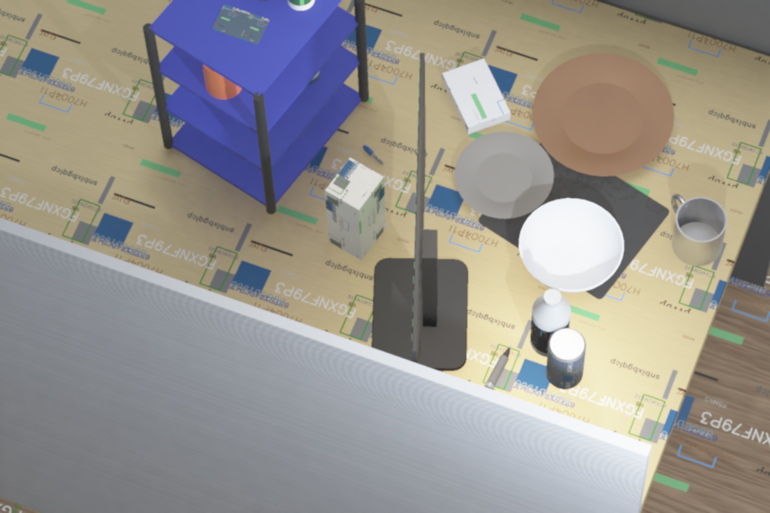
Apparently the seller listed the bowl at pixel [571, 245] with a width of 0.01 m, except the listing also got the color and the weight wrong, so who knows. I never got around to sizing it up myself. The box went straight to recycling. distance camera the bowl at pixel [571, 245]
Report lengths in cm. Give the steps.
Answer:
Actual span ≈ 18.7 cm
Opposite edges: (519, 245), (623, 245)
Apparent span = 623 - 519 = 104 px
Focal length ≈ 2810 px
Depth = focal length · actual span / apparent span = 2810 · 18.7 / 104 = 505.3 cm
